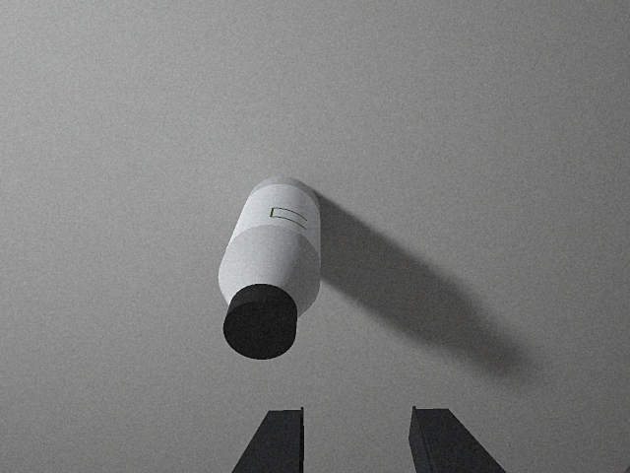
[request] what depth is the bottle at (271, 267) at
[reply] Close to 190 mm.
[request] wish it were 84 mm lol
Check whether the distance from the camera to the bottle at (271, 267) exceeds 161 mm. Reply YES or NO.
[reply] YES
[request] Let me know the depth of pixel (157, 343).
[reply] Maybe 340 mm.
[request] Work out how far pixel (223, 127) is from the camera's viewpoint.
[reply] Looks like 264 mm.
